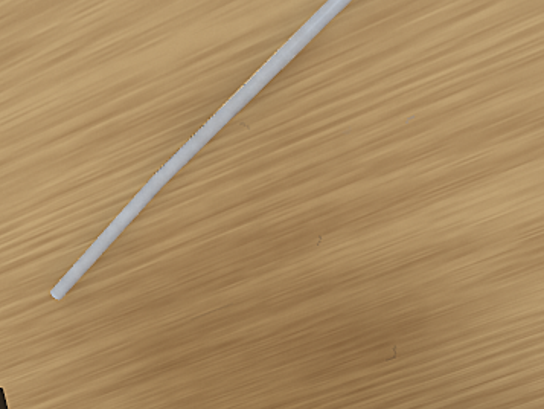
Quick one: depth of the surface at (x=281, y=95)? about 6.8 inches
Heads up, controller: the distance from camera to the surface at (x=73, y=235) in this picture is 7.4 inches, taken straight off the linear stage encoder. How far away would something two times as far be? 14.8 inches
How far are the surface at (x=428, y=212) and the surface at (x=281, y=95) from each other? about 2.1 inches
